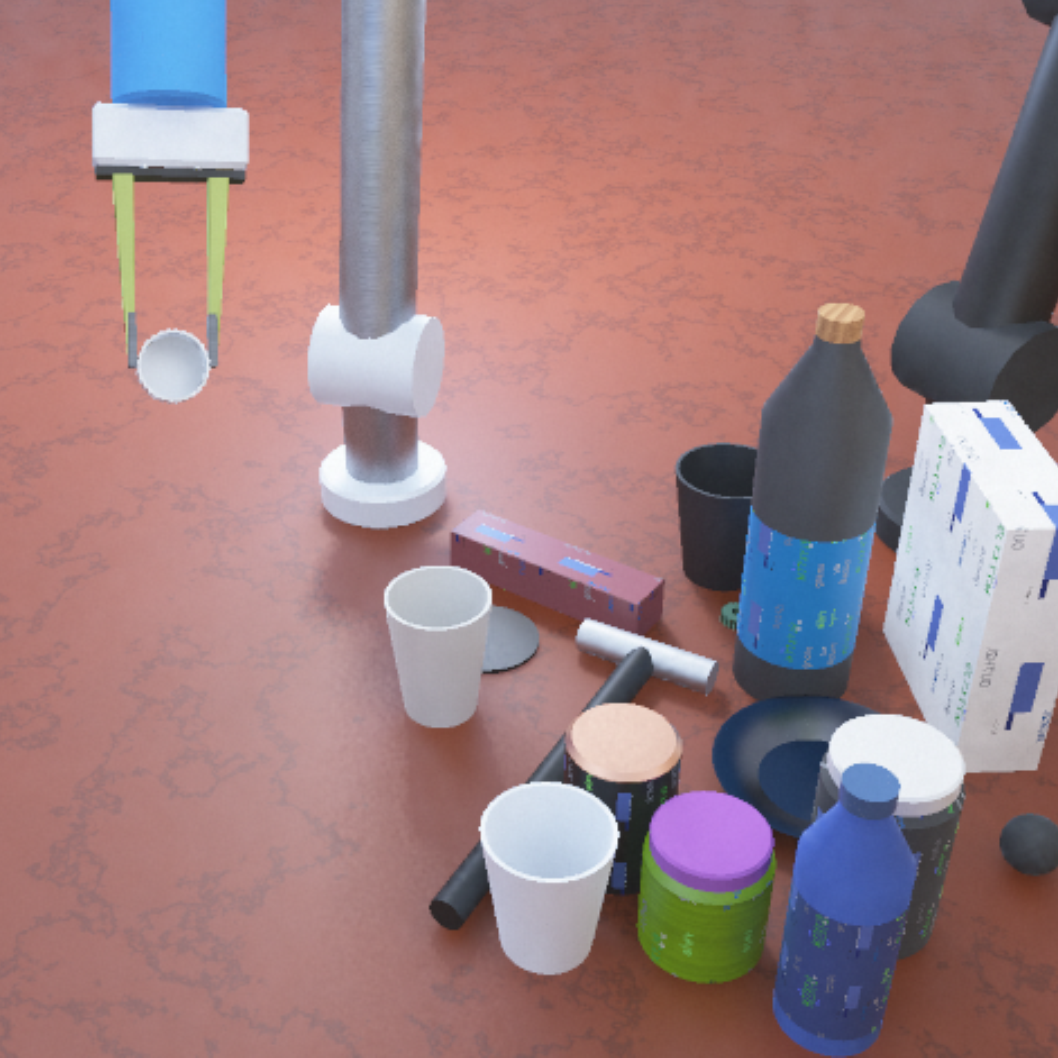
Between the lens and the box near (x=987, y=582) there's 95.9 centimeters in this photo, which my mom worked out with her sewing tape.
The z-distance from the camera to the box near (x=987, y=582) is 95.9 centimeters.
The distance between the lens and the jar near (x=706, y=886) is 84.9 centimeters.
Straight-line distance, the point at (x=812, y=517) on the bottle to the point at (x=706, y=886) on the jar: 29 centimeters.
